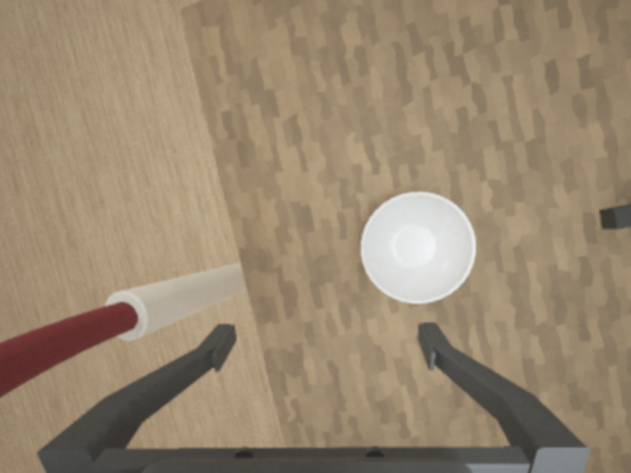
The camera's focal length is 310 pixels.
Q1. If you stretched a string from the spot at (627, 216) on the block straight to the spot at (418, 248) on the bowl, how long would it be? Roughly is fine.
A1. 26 cm.

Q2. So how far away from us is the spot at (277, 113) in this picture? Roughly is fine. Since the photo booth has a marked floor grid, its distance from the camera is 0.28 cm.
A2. It looks closer to 50 cm, so I'd double-check that 0.28 cm.

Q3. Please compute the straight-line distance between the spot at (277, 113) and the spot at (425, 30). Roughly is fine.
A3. 24 cm.

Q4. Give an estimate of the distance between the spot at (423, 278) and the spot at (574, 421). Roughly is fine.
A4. 30 cm.

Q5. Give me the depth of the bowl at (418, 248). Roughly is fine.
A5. 45 cm.

